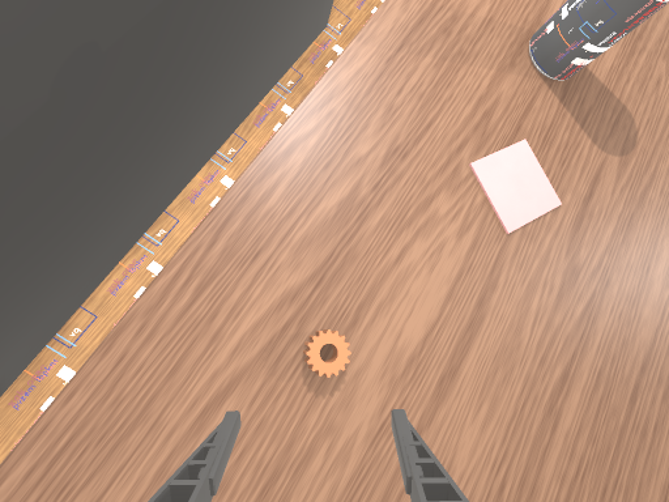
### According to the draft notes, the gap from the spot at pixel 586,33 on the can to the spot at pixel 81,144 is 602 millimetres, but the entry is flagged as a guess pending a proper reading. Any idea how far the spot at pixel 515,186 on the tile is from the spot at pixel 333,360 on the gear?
253 millimetres

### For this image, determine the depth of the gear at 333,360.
263 millimetres

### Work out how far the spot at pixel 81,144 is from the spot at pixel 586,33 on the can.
667 millimetres

